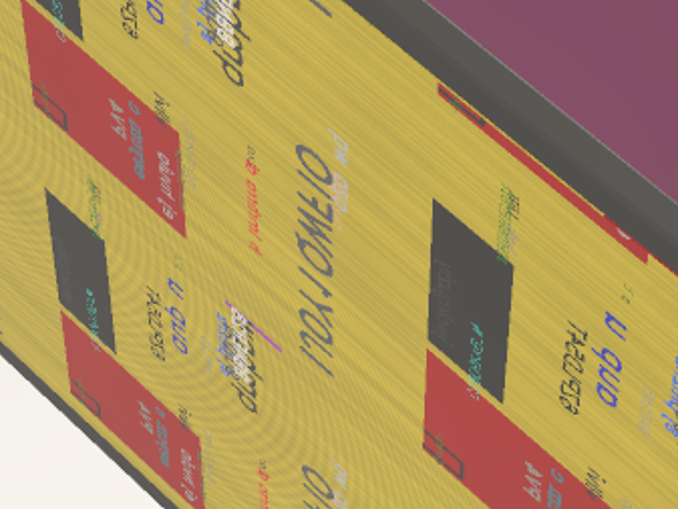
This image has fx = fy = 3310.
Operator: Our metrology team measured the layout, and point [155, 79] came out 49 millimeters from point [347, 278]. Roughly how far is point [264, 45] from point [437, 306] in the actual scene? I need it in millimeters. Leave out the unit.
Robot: 52
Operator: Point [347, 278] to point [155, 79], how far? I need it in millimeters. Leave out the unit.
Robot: 49
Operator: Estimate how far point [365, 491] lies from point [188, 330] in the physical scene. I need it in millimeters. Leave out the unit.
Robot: 49
